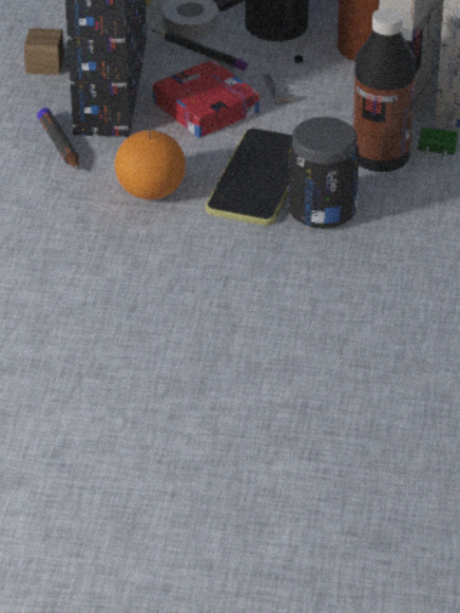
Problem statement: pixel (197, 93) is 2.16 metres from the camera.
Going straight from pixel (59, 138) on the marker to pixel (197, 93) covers 0.16 metres.
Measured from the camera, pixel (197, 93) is 2.16 metres away.
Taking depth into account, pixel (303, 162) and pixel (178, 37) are 0.36 metres apart.
